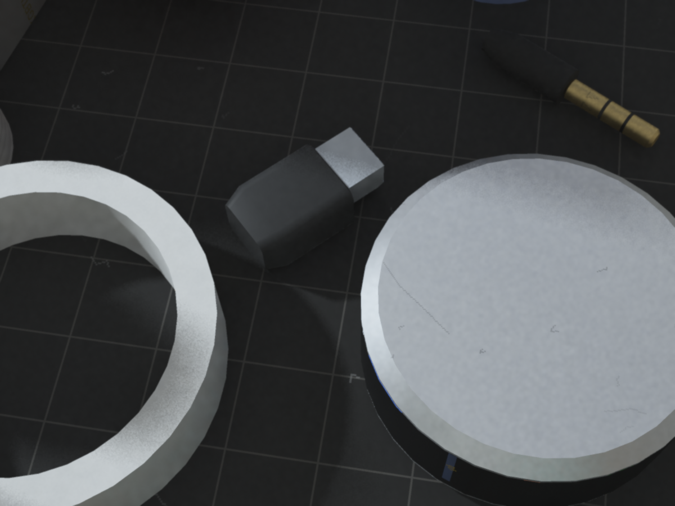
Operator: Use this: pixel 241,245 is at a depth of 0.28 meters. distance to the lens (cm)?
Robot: 28cm.
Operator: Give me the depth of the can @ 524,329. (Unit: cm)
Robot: 23cm.
